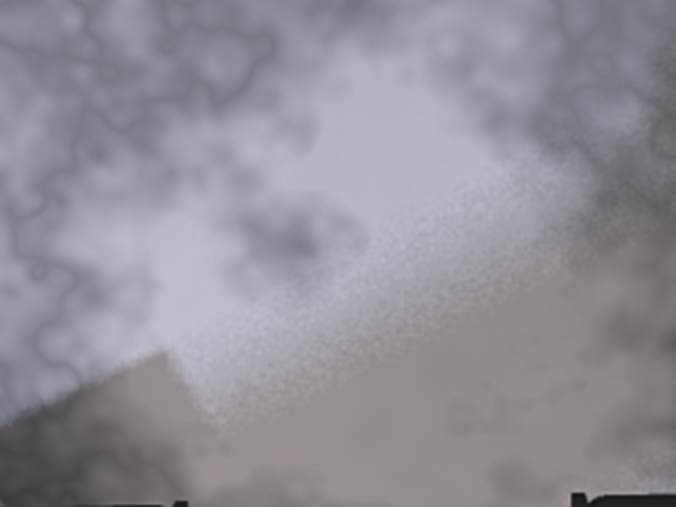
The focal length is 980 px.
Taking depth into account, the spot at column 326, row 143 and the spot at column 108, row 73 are 4.4 cm apart.
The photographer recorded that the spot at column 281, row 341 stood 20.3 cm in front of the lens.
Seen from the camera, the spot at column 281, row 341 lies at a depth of 20.3 cm.
